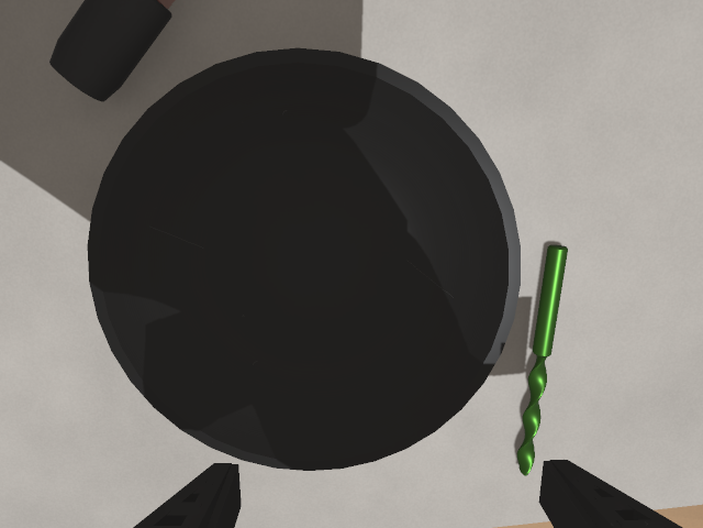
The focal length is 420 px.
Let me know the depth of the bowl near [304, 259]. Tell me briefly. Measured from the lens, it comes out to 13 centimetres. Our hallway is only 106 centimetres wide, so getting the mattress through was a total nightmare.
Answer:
Relative to the camera, the bowl near [304, 259] sits at a depth of 13 centimetres.
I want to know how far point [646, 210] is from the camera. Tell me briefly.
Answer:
The camera is separated from point [646, 210] by 13 centimetres.
